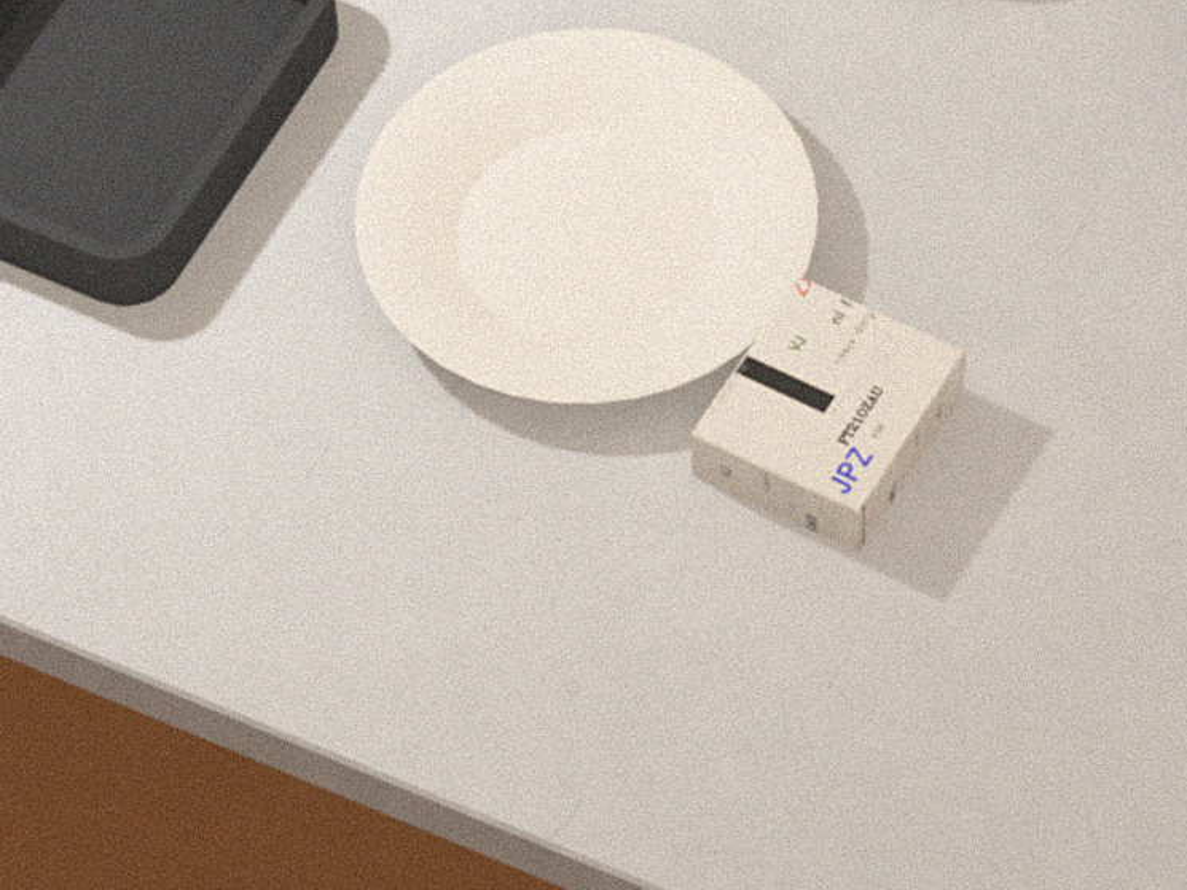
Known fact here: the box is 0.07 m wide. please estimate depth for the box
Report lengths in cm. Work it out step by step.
Real span = 7.0 cm (as stated)
Endpoints: (744, 358), (914, 468)
Span in pixels = √((914 − 744)² + (468 − 358)²) = 202 px
Focal length ≈ 5630 px
Depth = focal length × real span ÷ span in pixels = 5630 × 7.0 ÷ 202 = 195.1 cm
